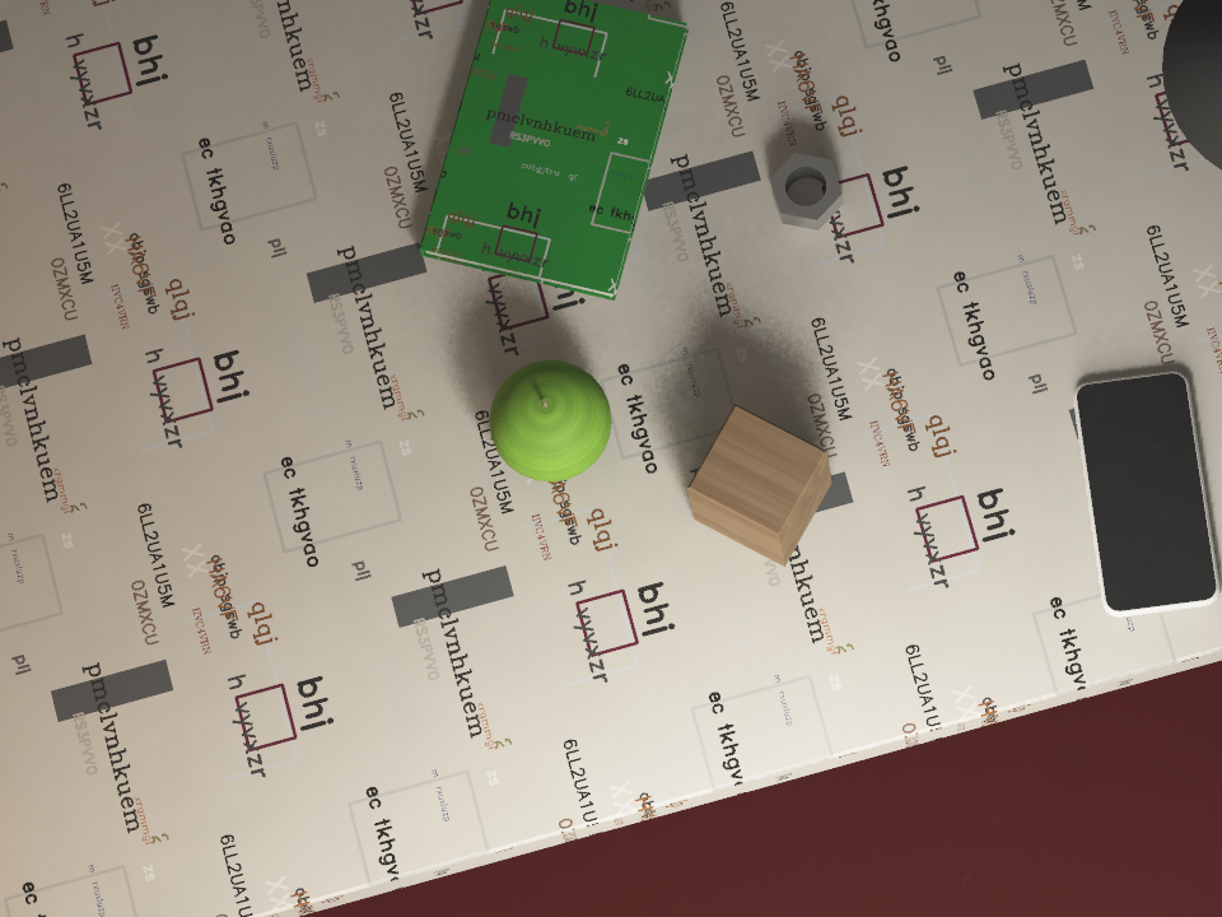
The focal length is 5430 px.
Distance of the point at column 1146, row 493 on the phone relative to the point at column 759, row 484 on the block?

0.23 m

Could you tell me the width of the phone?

0.07 m

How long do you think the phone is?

0.14 m

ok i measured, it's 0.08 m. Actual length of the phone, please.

0.08 m

